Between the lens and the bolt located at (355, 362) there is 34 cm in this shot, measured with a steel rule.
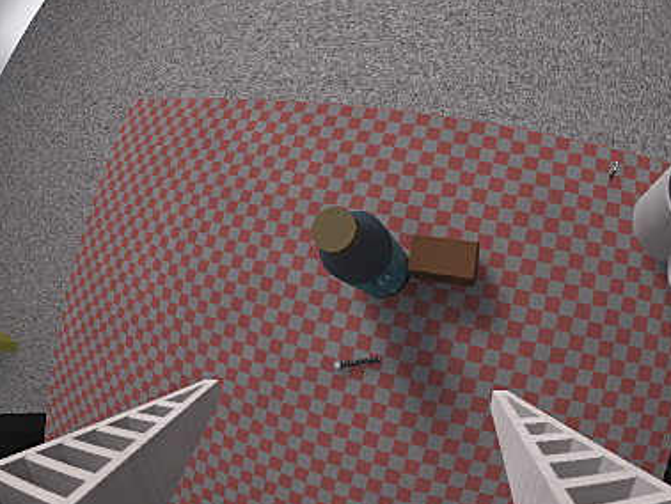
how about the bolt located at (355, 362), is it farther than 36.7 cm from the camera No.
